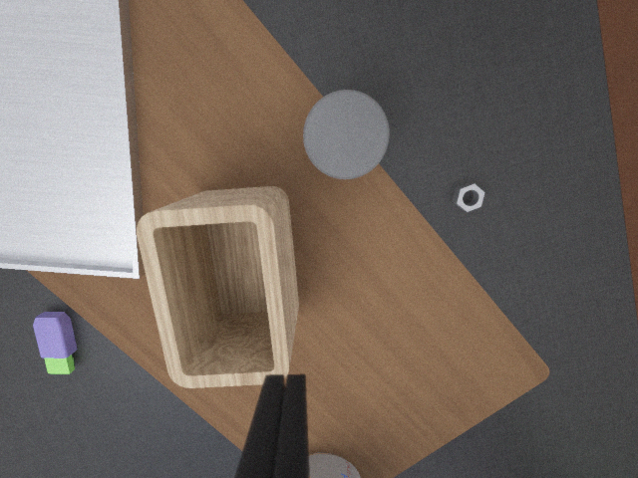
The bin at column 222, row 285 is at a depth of 241 millimetres.
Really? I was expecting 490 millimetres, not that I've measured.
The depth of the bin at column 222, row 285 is 241 millimetres.
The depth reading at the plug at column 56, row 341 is 246 millimetres.
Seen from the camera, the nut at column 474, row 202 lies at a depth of 221 millimetres.
